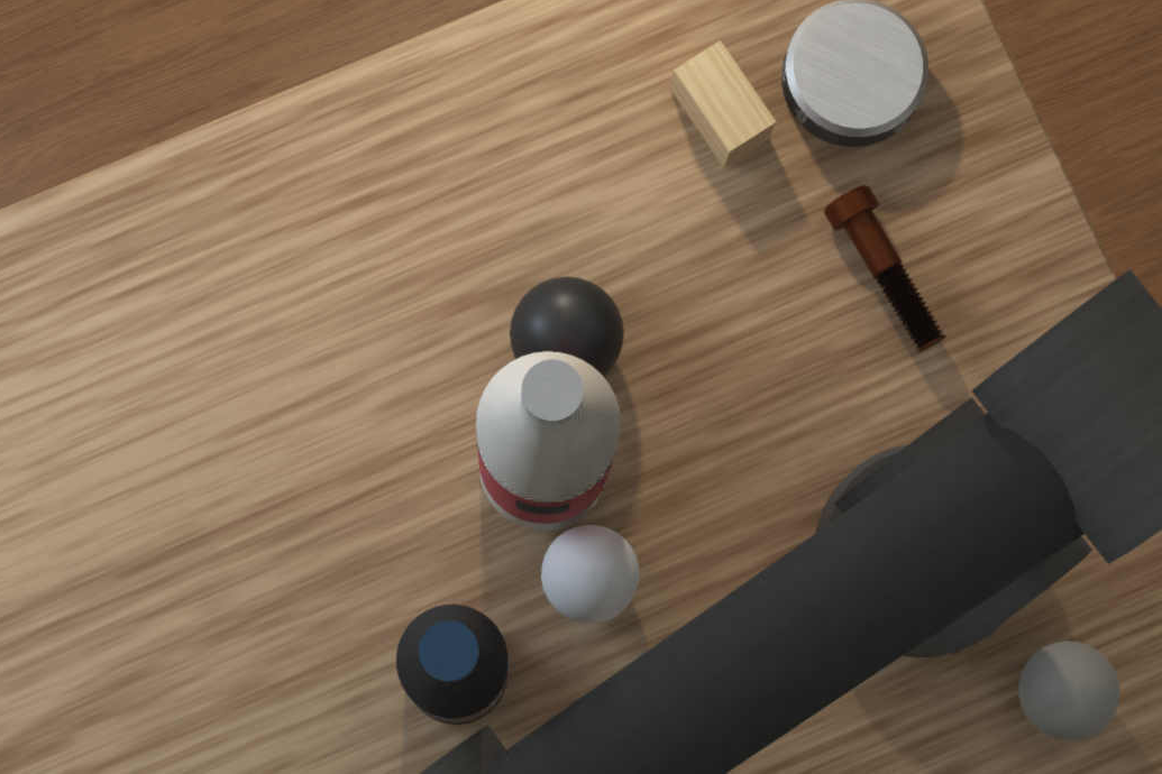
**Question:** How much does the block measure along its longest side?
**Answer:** It measures roughly 0.06m.

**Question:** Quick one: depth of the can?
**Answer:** About 1.62m.

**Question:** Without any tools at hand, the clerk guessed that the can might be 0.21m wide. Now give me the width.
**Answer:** I'd put it at 0.08m.

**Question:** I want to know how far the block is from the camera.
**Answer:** I'd estimate 1.61m.

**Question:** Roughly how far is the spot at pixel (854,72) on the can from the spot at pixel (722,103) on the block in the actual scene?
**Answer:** roughly 0.08m

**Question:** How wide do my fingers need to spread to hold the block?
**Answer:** My estimate is 0.04m.

